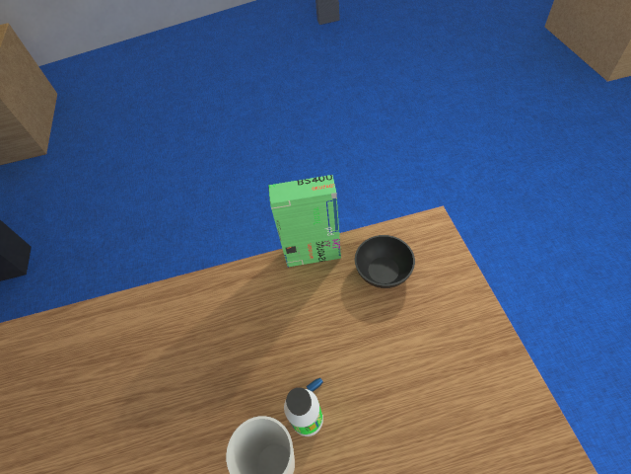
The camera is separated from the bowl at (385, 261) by 0.723 metres.
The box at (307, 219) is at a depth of 0.636 metres.
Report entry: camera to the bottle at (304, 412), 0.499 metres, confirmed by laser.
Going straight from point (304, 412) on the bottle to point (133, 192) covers 1.601 metres.
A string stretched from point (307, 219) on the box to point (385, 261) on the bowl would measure 0.173 metres.
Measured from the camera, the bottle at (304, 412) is 0.499 metres away.
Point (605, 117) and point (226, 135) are 1.713 metres apart.
